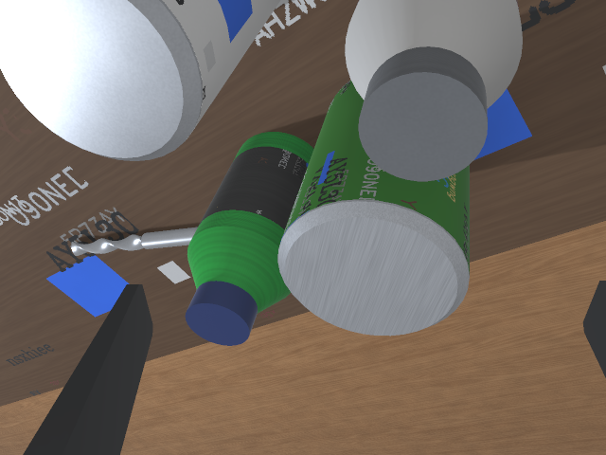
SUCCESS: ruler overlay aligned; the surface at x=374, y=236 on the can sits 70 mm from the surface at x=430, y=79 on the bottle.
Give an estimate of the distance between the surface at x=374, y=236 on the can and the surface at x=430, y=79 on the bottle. 70 mm.
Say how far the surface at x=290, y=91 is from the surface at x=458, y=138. 150 mm.
